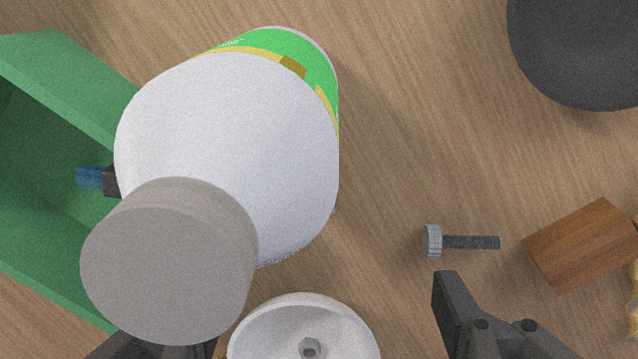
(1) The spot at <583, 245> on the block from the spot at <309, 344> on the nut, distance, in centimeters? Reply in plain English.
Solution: Straight-line distance, the spot at <583, 245> on the block to the spot at <309, 344> on the nut: 17 centimeters.
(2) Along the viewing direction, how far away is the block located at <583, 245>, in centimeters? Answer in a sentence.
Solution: In camera coordinates, the block located at <583, 245> has a depth of 22 centimeters.
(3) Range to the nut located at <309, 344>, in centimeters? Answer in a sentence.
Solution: The nut located at <309, 344> is at a depth of 28 centimeters.
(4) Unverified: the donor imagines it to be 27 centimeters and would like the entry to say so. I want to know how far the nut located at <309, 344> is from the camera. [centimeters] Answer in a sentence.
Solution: The camera is separated from the nut located at <309, 344> by 28 centimeters.
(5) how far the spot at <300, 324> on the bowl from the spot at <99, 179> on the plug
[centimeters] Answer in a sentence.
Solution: Taking depth into account, the spot at <300, 324> on the bowl and the spot at <99, 179> on the plug are 15 centimeters apart.
